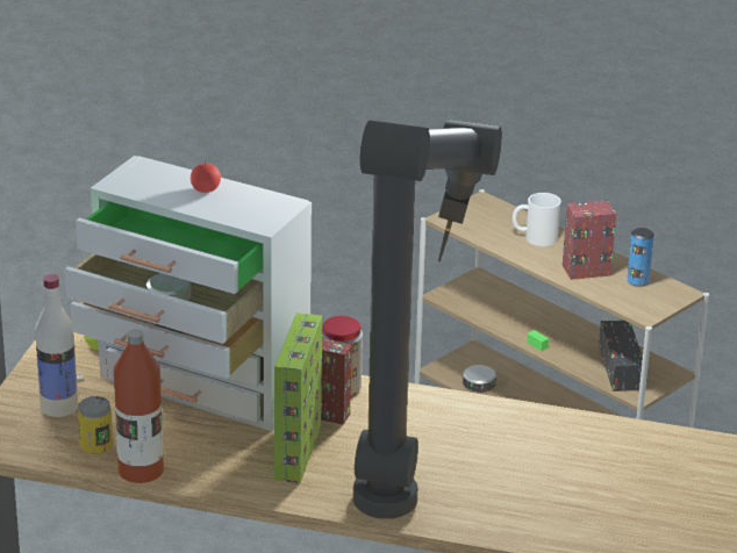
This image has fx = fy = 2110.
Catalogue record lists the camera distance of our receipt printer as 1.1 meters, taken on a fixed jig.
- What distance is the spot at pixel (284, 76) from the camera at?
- 7.56 meters
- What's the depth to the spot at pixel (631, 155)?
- 7.08 meters
